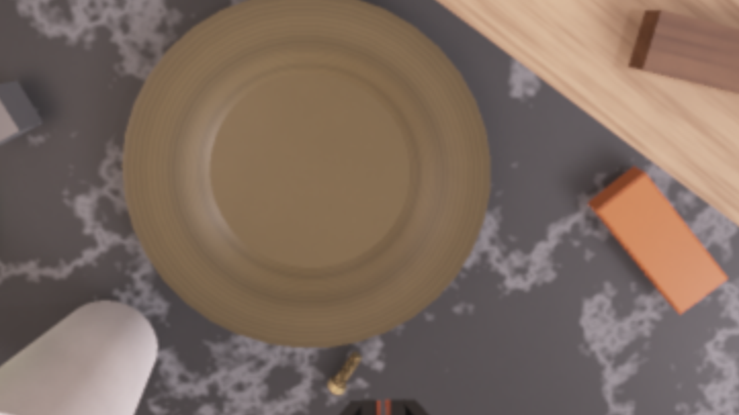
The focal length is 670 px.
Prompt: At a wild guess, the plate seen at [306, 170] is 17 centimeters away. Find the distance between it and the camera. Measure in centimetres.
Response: 31.5 centimeters.

